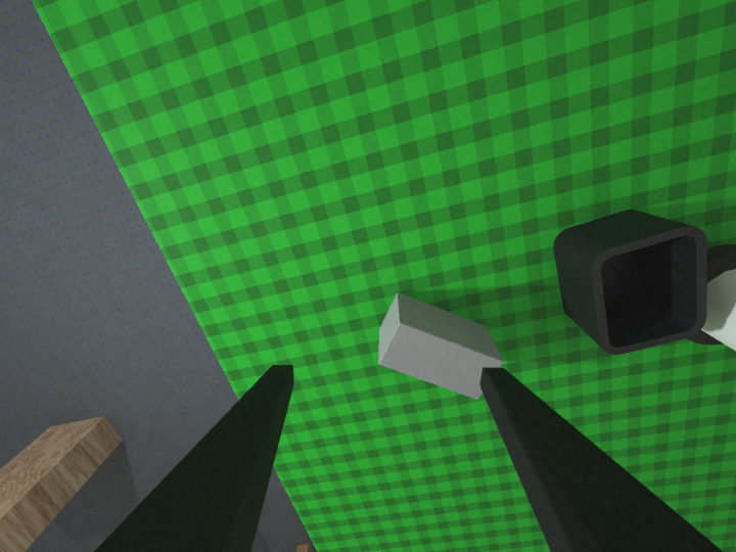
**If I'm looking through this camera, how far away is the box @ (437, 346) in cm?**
27 centimetres

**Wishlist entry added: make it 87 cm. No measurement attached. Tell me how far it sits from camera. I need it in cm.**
27 centimetres

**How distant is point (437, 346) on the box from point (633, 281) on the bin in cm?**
19 centimetres

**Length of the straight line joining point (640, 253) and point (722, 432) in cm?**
25 centimetres

